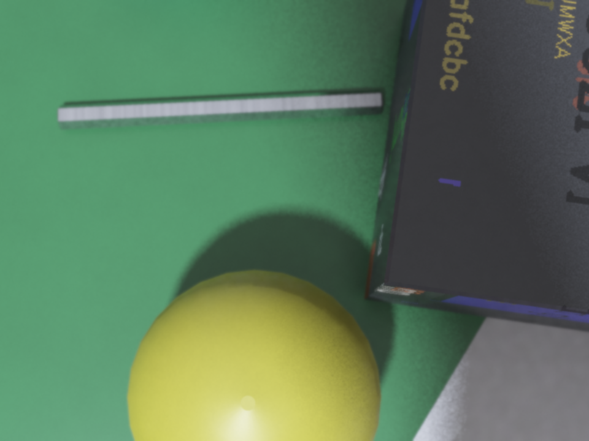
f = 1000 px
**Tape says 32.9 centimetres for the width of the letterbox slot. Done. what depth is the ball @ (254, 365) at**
20 centimetres

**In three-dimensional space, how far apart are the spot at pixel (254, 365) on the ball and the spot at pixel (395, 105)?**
7.7 centimetres

